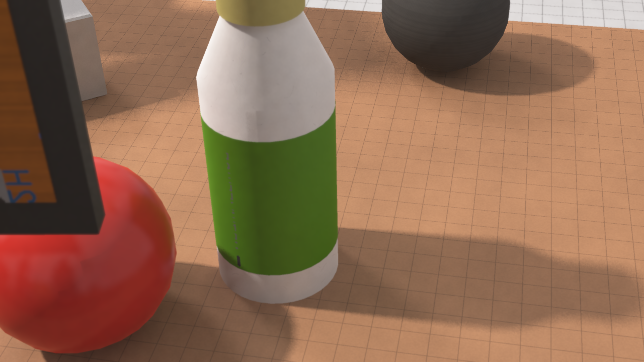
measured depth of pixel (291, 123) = 31.8 cm
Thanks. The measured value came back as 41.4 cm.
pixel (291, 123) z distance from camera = 41.4 cm
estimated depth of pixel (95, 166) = 43.1 cm
